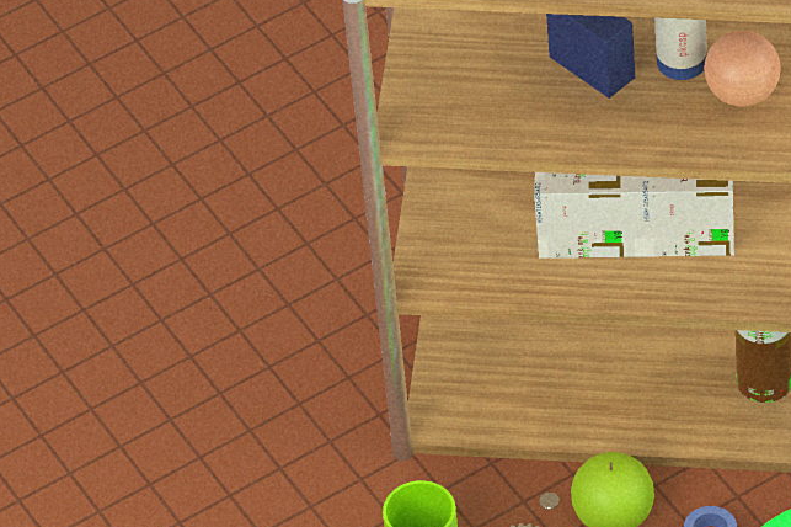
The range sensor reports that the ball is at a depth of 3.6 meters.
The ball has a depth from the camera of 3.6 meters.
